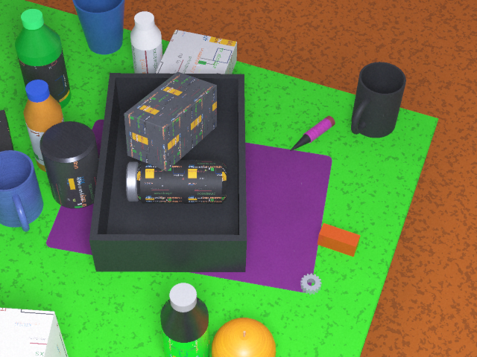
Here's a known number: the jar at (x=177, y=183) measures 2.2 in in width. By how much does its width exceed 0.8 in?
Going by the figure you gave, it's 1.4 in.

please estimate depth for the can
44.1 in from the camera.

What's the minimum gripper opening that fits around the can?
2.8 in

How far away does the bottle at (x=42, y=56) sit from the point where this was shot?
The camera is 48.3 in from the bottle at (x=42, y=56).

